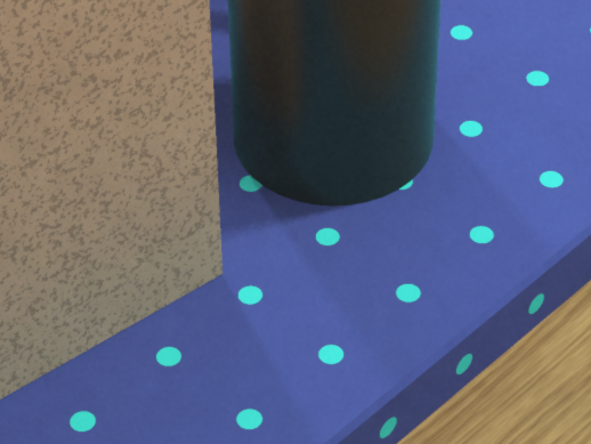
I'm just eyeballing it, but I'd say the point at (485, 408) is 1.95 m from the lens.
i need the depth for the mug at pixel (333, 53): The mug at pixel (333, 53) sits 0.669 m from the camera.
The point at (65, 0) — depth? Seen from the camera, the point at (65, 0) lies at a depth of 0.575 m.
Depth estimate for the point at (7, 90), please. The camera depth at the point at (7, 90) is 0.582 m.
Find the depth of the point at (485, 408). Seen from the camera, the point at (485, 408) lies at a depth of 1.614 m.
